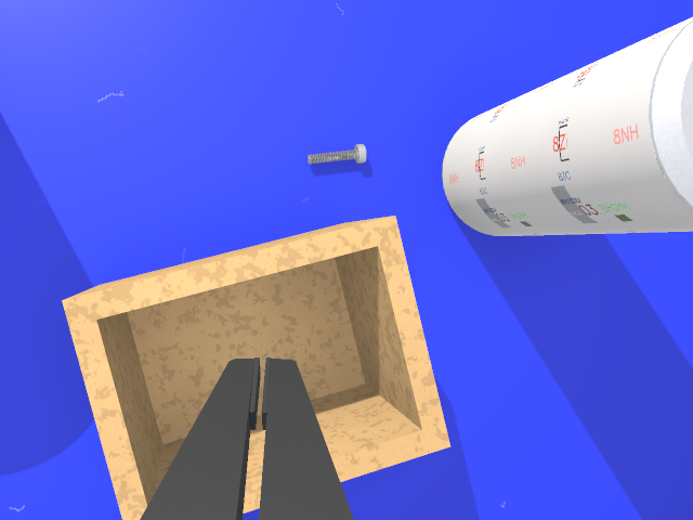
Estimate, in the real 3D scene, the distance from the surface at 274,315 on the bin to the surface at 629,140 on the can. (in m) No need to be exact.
They're about 0.15 metres apart.
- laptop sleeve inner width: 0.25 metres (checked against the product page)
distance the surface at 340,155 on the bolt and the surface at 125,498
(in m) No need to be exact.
Roughly 0.15 metres.
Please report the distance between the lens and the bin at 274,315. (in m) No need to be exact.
It's 0.26 metres away.
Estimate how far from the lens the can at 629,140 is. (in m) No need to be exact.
Depth: 0.16 metres.
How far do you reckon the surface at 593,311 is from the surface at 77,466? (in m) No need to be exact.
Roughly 0.23 metres.
